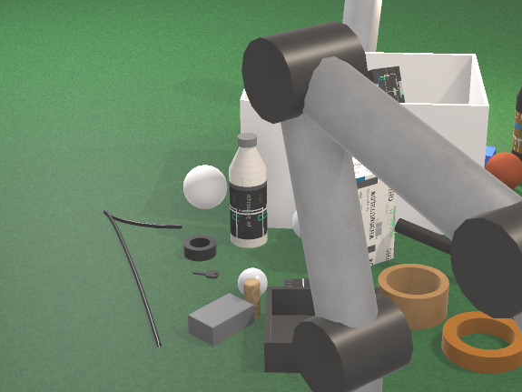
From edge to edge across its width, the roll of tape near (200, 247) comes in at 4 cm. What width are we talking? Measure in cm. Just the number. 4
